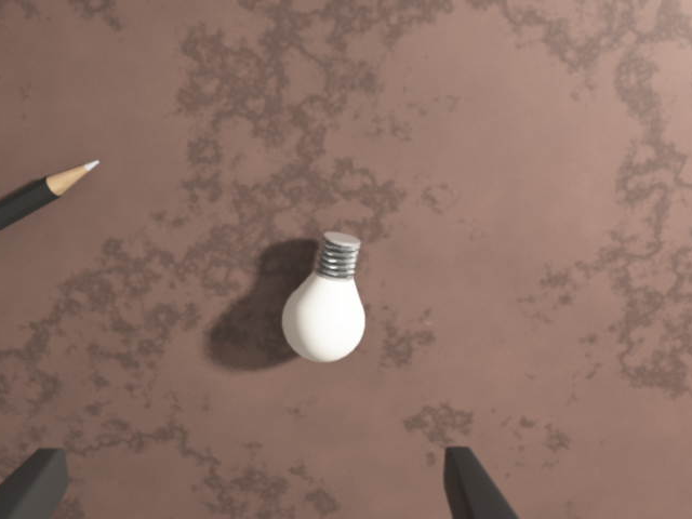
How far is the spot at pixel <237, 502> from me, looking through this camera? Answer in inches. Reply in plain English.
Estimated at 10.8 inches.

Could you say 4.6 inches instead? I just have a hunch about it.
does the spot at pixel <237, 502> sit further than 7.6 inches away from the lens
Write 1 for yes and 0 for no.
1

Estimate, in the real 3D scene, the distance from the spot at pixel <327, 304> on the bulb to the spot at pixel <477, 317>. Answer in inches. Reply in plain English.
About 2.5 inches apart.

